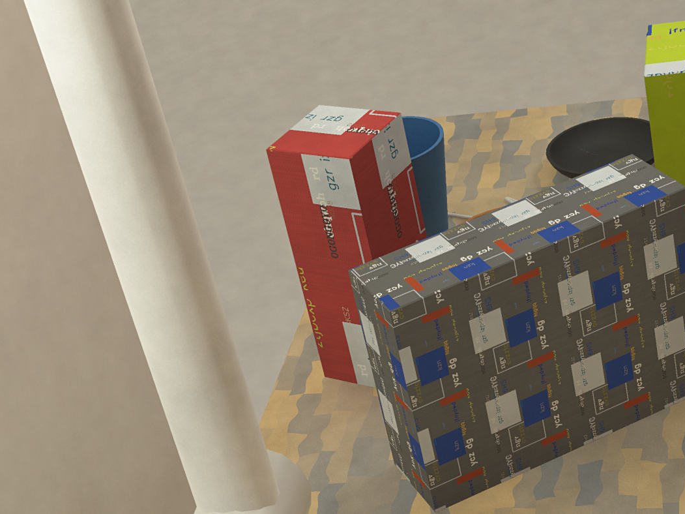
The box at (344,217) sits 1.111 meters from the camera.
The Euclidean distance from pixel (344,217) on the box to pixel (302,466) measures 0.18 meters.
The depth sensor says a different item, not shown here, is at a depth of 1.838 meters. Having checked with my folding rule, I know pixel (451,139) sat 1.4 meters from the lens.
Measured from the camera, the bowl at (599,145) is 1.322 meters away.
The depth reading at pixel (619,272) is 0.954 meters.
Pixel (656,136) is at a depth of 1.095 meters.
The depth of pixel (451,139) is 1.4 meters.
